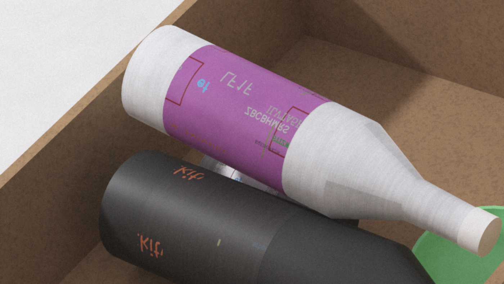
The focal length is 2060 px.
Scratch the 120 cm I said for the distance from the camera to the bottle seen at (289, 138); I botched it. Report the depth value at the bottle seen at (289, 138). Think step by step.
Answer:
Physical size ≈ 30.6 cm
Opposite edges: (131, 58), (496, 241)
Size in pixels = √((496 − 131)² + (241 − 58)²) = 408 px
Depth = focal length × physical size / size in pixels = 2060 × 30.6 / 408 = 154.5 cm
